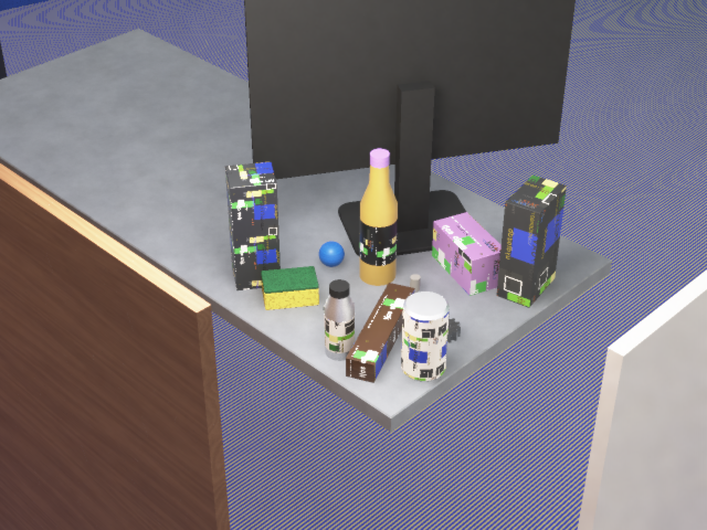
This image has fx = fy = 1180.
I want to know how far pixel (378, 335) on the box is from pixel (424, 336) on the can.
0.3 ft.
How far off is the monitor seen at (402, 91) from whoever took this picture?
6.1 ft.
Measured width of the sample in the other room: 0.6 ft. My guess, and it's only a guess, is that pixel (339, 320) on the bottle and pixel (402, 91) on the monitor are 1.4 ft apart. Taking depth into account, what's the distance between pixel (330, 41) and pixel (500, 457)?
4.5 ft.
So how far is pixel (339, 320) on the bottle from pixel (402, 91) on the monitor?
1.3 ft.
